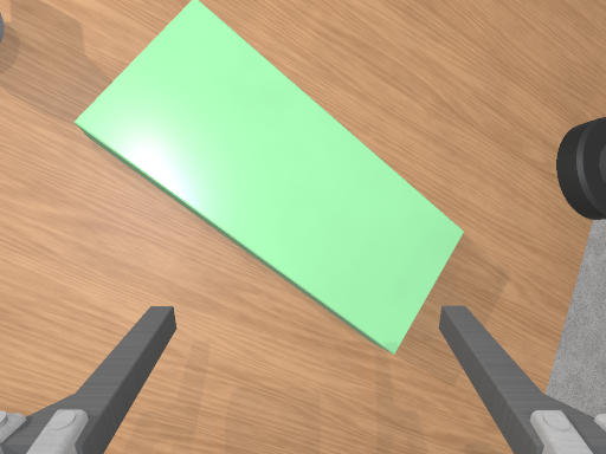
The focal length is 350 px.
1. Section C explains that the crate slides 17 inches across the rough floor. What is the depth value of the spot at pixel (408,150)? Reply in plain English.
I'd say 10.4 inches.
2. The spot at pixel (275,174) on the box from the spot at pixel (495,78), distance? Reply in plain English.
8.7 inches or so.
